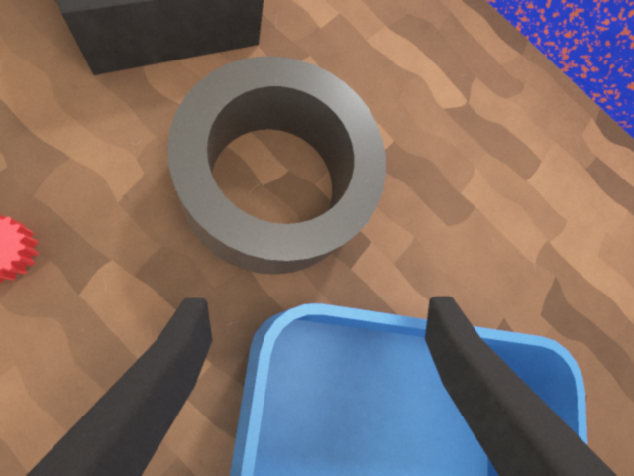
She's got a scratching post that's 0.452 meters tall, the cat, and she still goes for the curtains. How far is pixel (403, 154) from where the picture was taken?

roughly 0.278 meters

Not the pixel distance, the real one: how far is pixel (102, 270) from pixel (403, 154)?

roughly 0.201 meters

